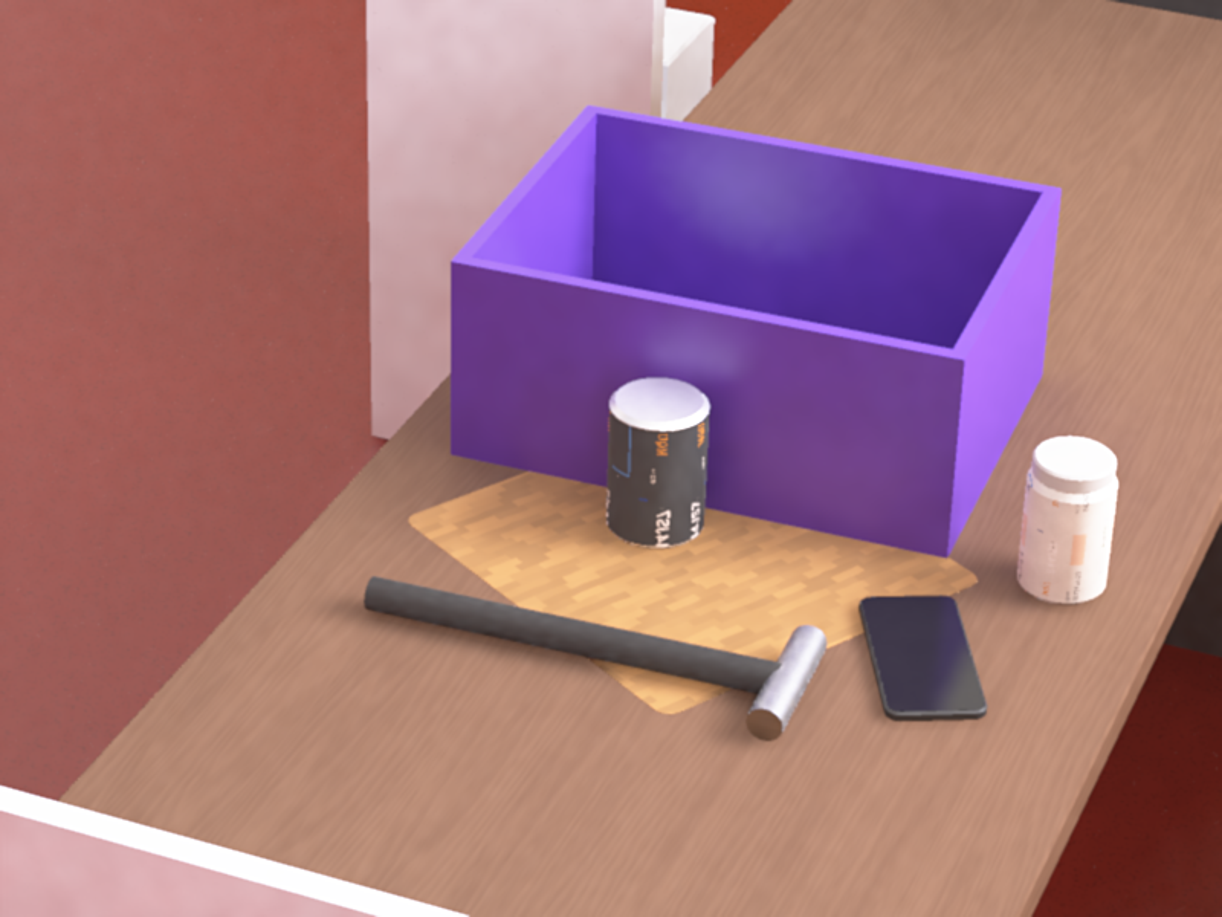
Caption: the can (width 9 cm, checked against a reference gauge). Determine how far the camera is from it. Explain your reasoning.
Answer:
True size = 9.0 cm (from the question)
Opposite edges: (609, 462), (707, 465)
Size in pixels = √((707 - 609)² + (465 - 462)²) = 98 px
Focal length ≈ 3430 px
Distance = focal length × true size / size in pixels = 3430 × 9.0 / 98 = 315.0 cm
